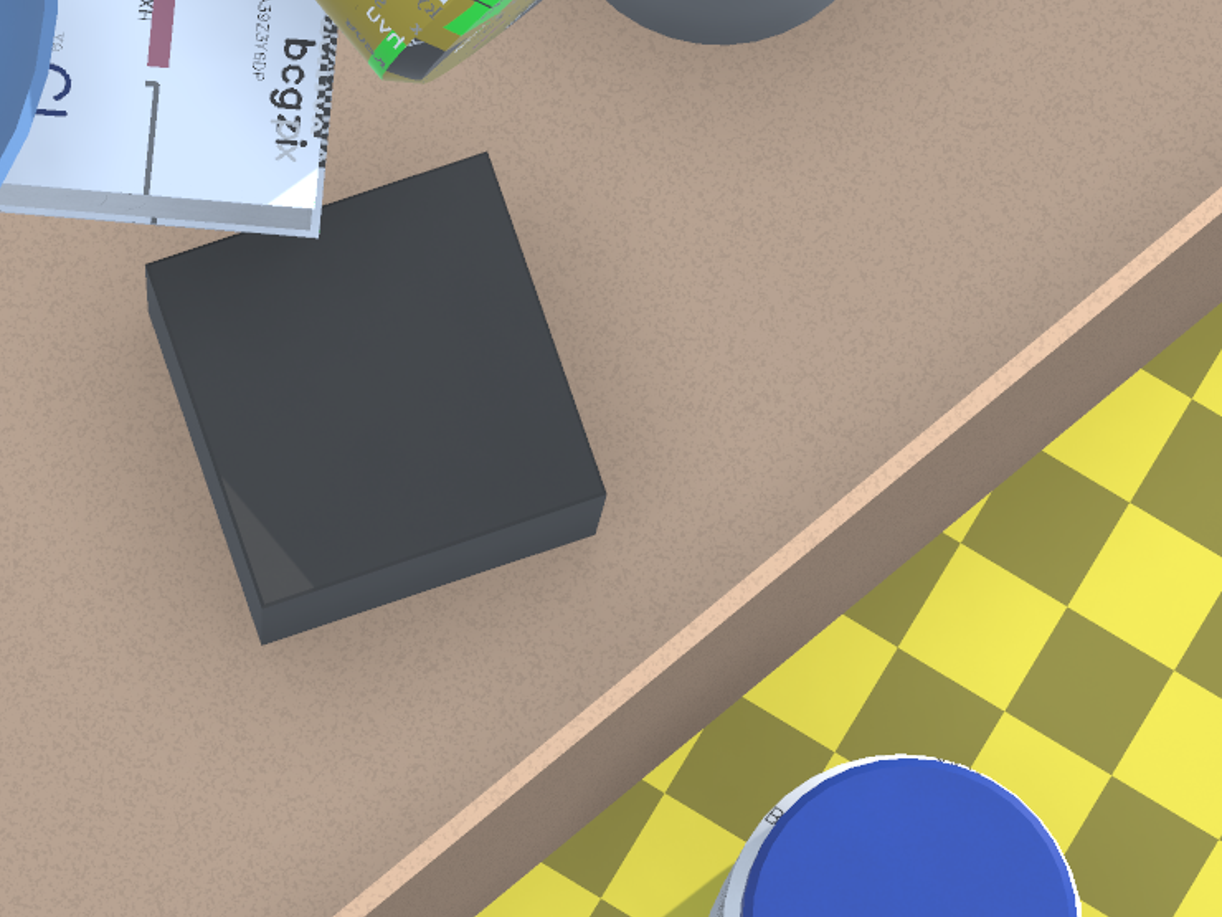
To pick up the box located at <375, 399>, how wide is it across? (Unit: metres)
The box located at <375, 399> measures 0.08 m across.
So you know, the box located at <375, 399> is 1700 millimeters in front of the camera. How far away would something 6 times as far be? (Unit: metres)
Going by the figure you gave, it's 10.2 m.
